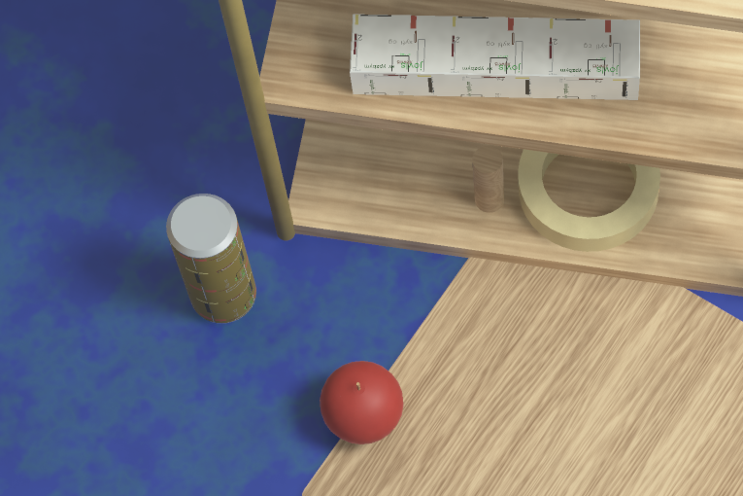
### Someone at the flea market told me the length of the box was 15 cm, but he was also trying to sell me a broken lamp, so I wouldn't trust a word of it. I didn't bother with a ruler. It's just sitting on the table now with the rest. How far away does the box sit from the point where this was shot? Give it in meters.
roughly 1.67 m

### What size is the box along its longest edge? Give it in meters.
roughly 0.2 m

